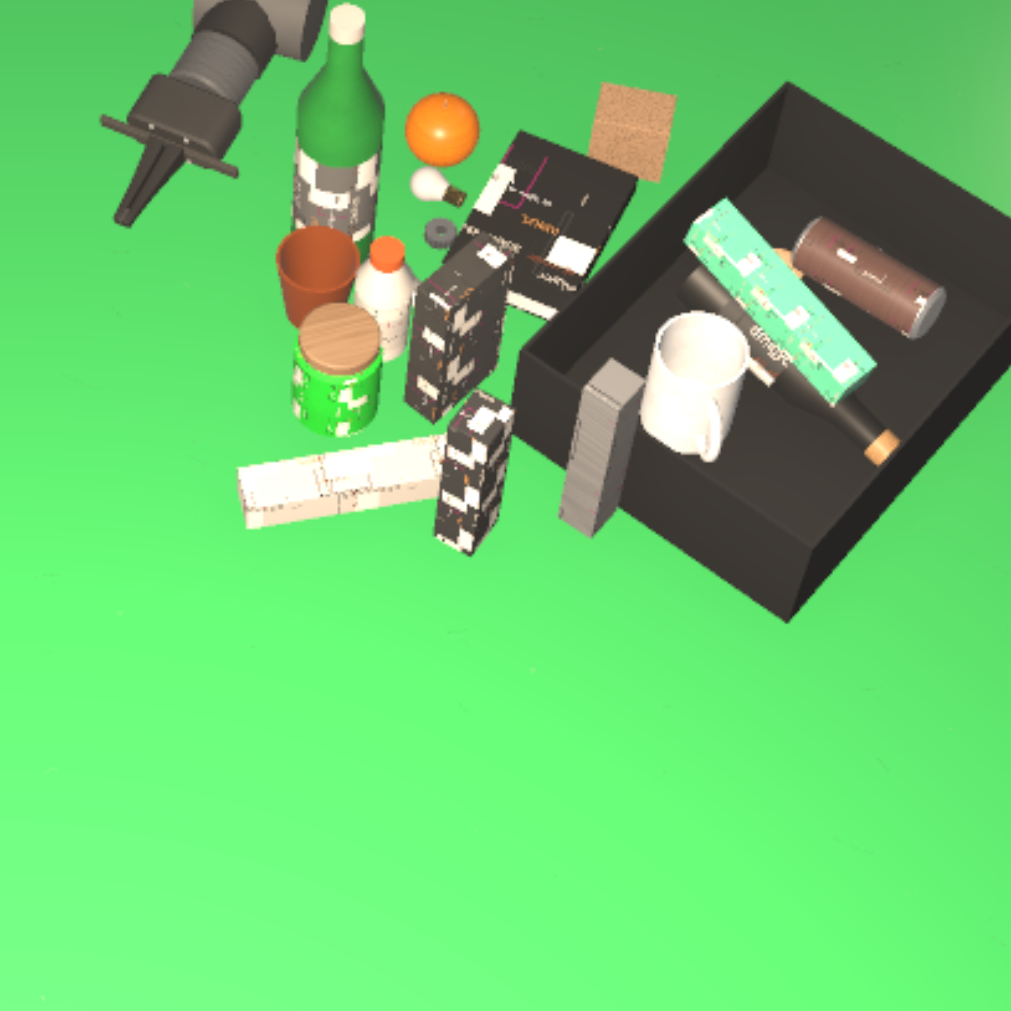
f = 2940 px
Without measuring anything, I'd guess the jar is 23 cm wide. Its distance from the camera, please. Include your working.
Real size ≈ 7.4 cm
Endpoints: (293, 367), (380, 372)
Size in the image = sqrt((380 - 293)^2 + (372 - 367)^2) = 87 px
Depth = focal length * real size / size in the image = 2940 * 7.4 / 87 = 250.1 cm
